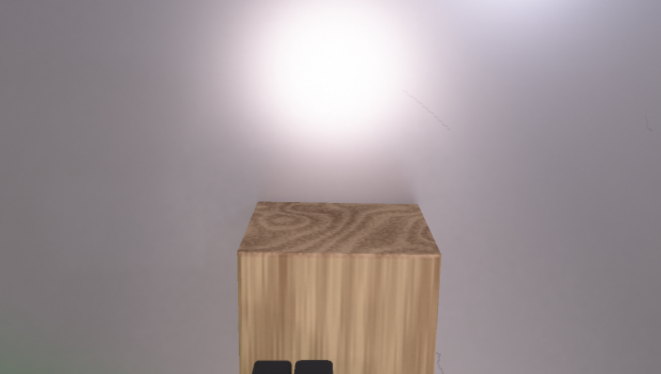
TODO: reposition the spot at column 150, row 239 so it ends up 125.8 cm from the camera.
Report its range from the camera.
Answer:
21.3 cm
